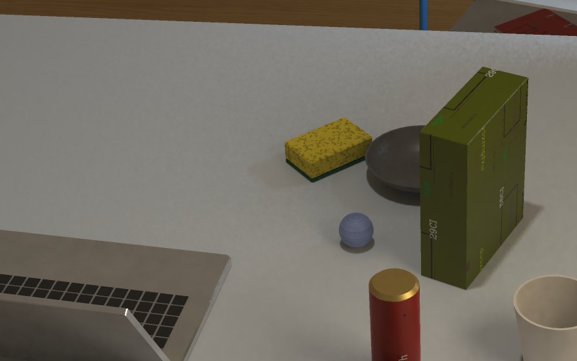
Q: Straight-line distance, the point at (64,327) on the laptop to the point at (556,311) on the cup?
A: About 0.53 meters
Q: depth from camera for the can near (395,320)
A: About 1.41 meters
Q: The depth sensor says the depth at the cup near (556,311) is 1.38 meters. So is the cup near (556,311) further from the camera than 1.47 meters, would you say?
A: No
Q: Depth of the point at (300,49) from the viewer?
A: About 1.94 meters
